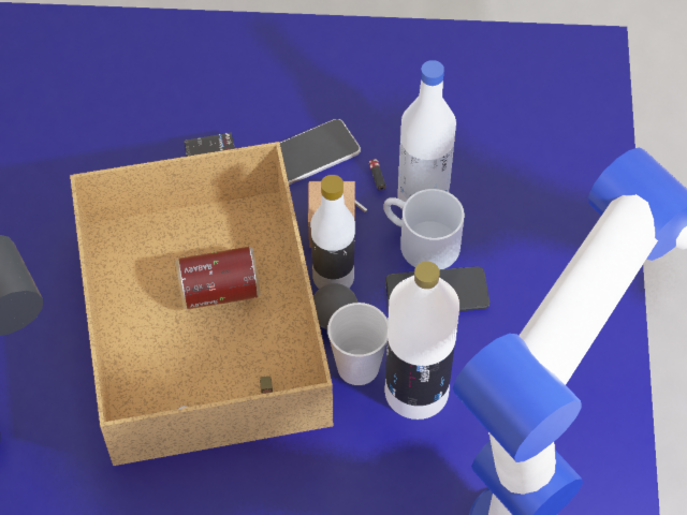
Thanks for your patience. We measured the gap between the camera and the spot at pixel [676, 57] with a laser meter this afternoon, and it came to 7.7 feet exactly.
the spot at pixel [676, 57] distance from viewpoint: 7.7 feet.
